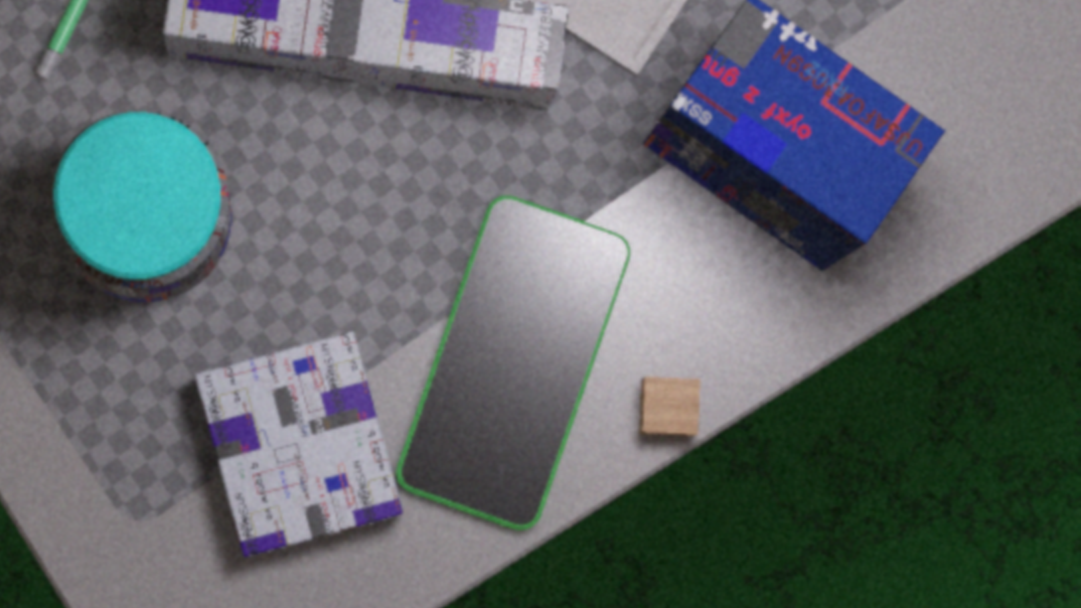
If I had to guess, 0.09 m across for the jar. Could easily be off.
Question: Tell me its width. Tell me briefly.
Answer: Close to 0.08 m.

